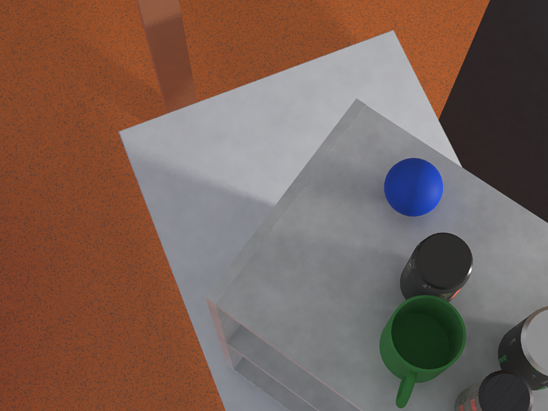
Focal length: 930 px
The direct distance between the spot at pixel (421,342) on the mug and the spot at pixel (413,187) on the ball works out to 17 centimetres.
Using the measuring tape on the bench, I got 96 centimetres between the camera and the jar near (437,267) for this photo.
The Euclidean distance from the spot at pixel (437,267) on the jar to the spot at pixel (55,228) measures 176 centimetres.
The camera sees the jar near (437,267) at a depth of 96 centimetres.
